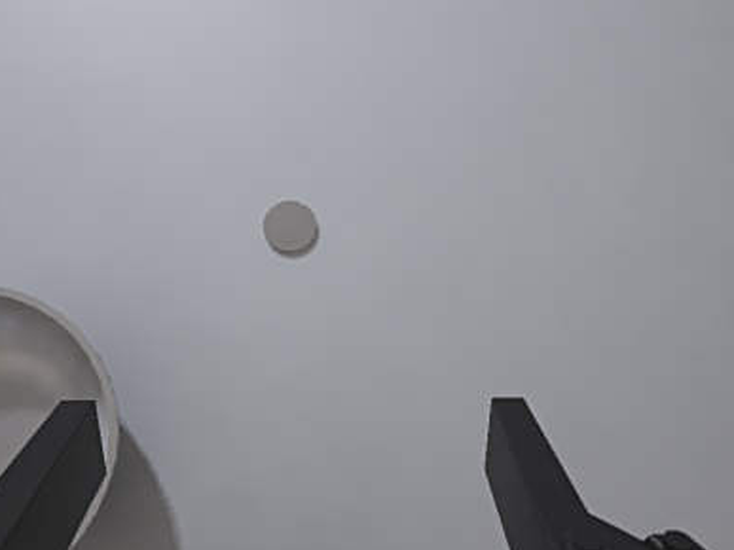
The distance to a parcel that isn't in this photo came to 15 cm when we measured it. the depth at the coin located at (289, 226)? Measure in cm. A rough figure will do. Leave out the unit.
29
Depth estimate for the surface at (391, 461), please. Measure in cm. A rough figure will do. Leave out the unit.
27
